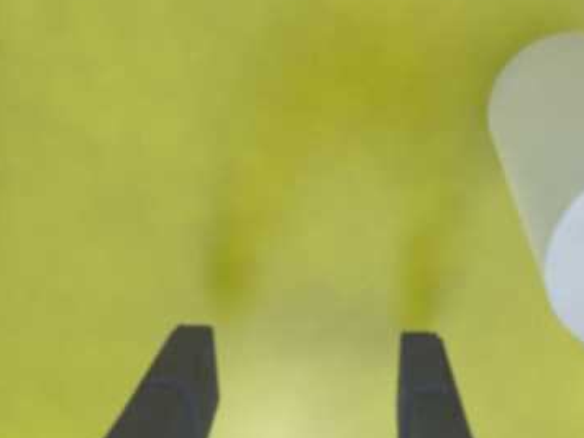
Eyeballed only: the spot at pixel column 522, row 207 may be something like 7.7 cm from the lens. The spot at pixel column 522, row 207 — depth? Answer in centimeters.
7.6 cm

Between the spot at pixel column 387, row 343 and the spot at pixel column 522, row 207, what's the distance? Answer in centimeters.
6.3 cm

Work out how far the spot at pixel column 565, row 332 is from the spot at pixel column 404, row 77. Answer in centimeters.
6.2 cm

